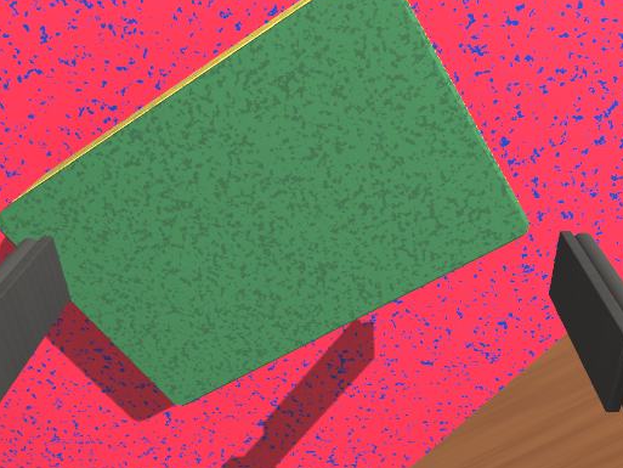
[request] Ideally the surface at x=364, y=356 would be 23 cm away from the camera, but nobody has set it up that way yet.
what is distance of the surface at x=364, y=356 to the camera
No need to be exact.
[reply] I'd say 20 cm.
